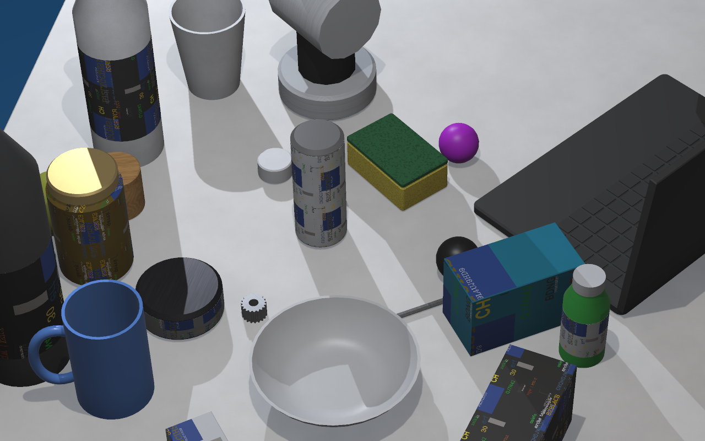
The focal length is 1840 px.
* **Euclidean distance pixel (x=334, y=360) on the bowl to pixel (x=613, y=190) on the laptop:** 0.36 m
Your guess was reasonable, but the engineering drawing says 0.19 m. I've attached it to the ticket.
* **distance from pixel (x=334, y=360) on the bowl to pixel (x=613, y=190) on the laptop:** 0.19 m
